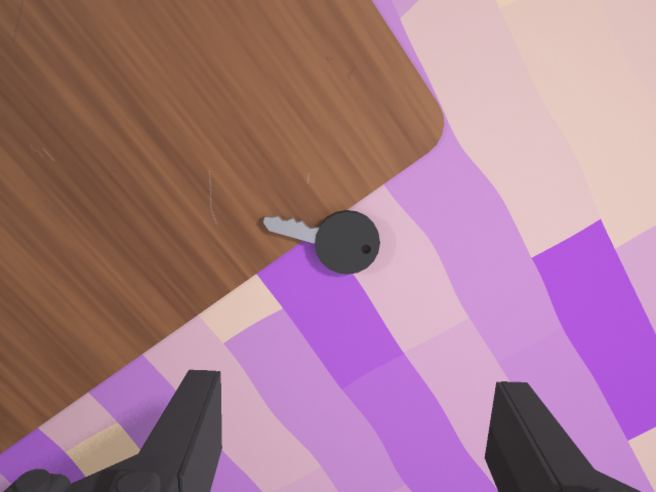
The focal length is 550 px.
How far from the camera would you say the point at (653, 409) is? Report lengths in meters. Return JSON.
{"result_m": 0.249}
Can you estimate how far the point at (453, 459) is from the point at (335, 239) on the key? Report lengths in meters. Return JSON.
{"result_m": 0.124}
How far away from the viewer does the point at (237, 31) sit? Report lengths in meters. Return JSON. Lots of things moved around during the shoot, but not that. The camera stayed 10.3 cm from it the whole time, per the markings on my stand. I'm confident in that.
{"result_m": 0.103}
